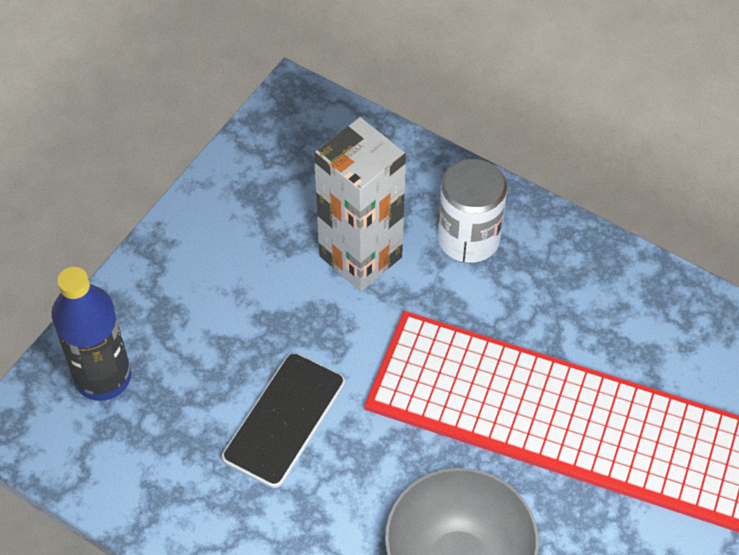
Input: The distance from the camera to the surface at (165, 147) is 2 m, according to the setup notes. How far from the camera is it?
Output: It's 2 m.
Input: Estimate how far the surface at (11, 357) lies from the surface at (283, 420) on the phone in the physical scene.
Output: It comes to 0.69 m.
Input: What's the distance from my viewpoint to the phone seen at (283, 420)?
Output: Depth: 1.24 m.
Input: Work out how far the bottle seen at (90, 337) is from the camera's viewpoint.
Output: It's 1.17 m away.
